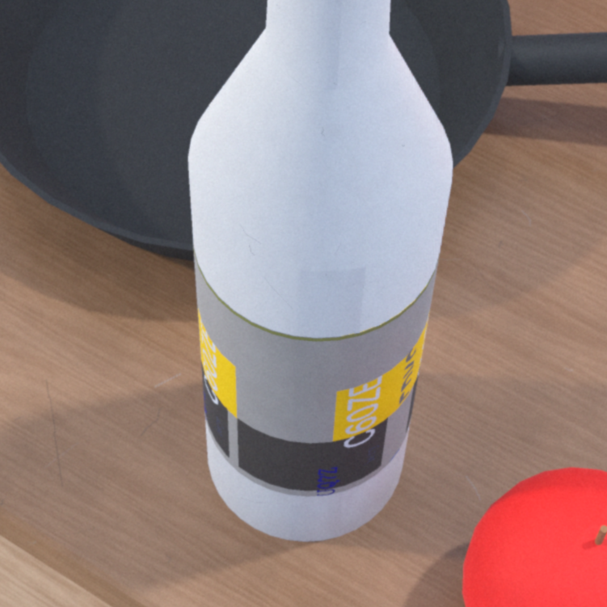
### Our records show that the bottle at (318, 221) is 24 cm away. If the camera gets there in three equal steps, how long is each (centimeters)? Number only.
8

